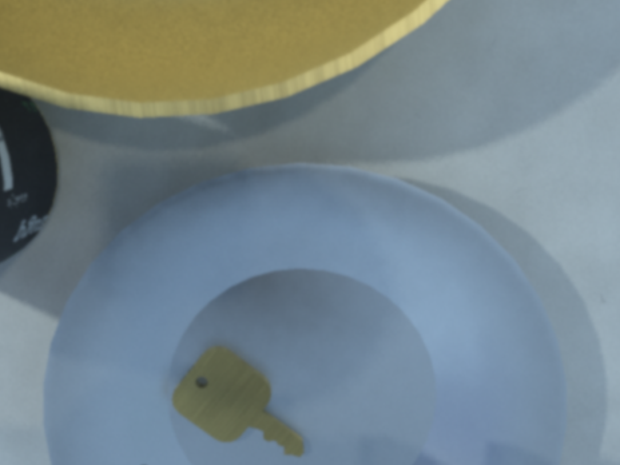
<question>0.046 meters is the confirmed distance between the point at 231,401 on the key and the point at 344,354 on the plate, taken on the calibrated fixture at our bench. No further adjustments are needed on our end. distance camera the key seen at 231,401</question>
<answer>about 0.238 meters</answer>
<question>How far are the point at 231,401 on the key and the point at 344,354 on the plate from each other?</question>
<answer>0.046 meters</answer>
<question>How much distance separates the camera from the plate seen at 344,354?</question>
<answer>about 0.24 meters</answer>
